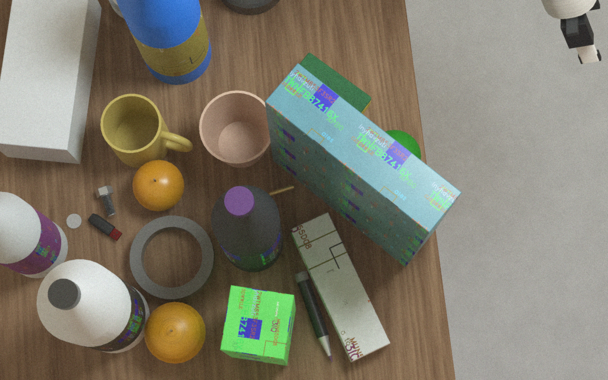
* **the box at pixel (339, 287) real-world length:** 18 cm
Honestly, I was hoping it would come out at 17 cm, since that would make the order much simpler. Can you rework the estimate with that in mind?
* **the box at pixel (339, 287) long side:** 18 cm
